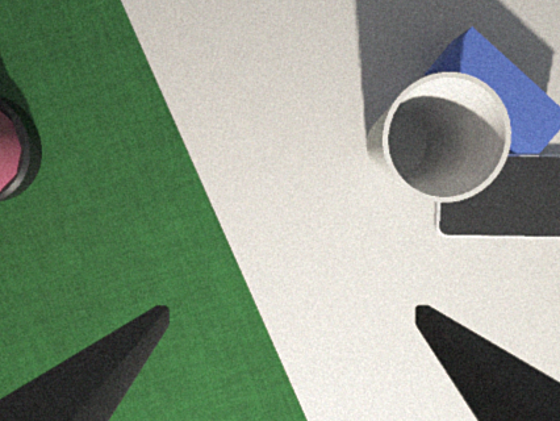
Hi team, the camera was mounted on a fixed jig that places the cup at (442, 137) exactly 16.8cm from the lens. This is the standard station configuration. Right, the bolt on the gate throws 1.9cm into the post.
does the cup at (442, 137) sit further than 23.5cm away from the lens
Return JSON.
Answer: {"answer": false}
